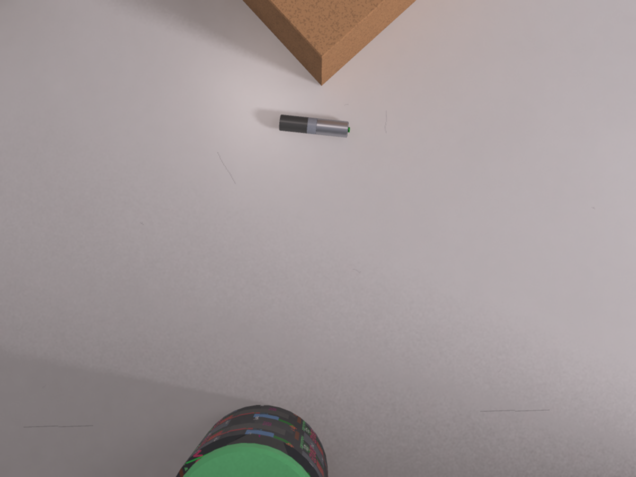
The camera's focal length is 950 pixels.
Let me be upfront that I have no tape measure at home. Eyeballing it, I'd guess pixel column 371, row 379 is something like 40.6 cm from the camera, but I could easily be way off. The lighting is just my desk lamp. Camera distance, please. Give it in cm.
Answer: 60.6 cm.
